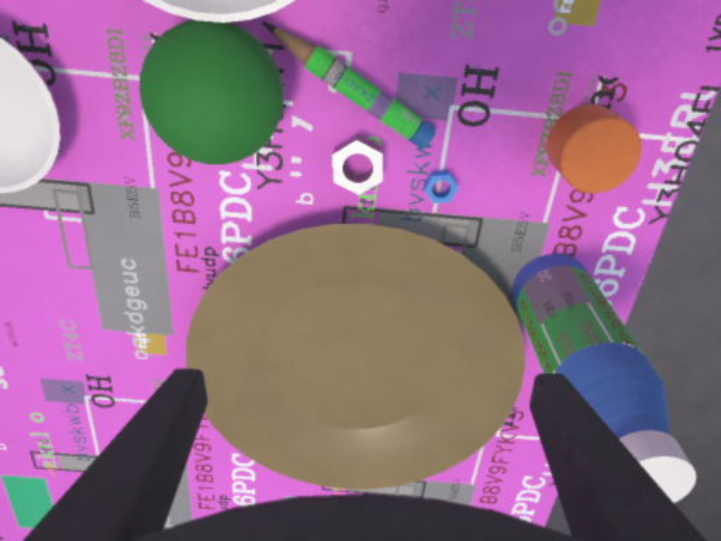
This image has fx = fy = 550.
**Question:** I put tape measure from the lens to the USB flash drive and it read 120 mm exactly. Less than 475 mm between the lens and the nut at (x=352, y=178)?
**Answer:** yes

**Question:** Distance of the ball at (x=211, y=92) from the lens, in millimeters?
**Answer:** 224 mm

